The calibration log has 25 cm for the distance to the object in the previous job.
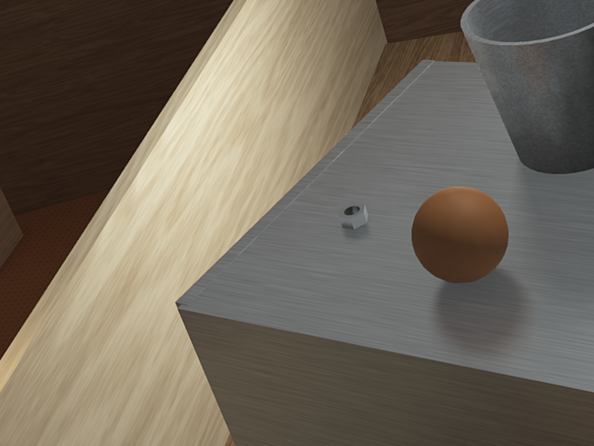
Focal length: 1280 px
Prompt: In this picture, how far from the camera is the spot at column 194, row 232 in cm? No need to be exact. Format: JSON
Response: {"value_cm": 135}

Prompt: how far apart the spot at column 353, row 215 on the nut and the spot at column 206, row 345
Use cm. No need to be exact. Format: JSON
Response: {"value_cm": 10}

